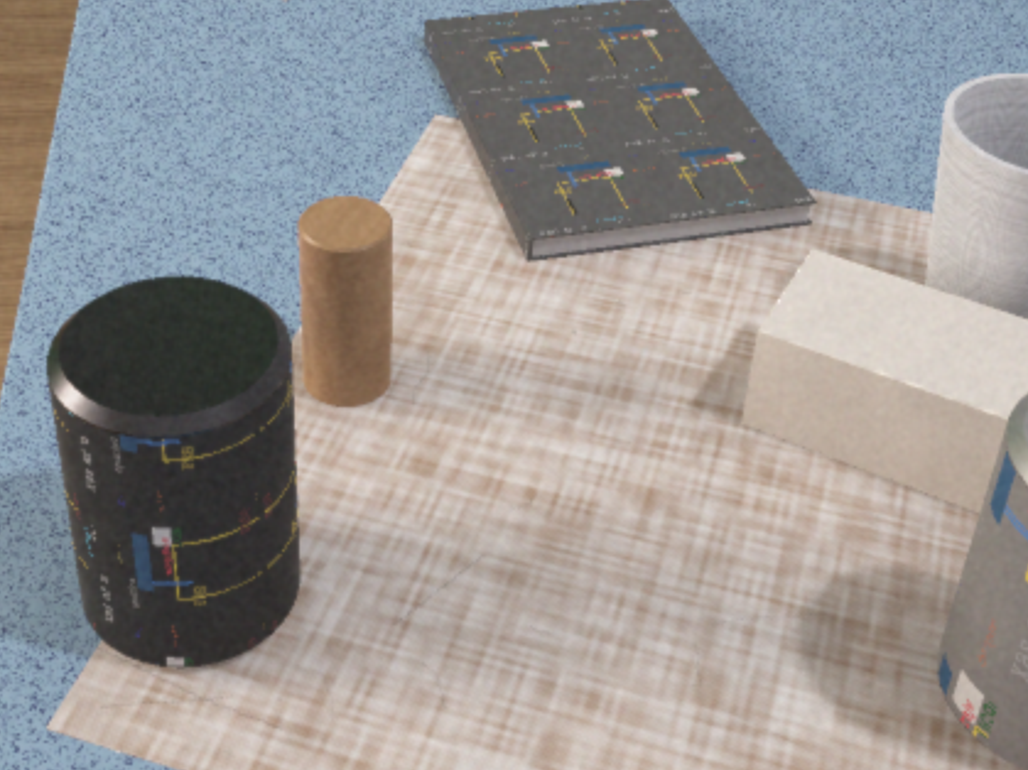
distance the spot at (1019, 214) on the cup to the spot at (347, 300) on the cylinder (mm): 248
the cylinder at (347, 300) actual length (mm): 82
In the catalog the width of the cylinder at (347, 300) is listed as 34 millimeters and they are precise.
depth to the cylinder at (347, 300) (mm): 620
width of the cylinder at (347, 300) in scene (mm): 34
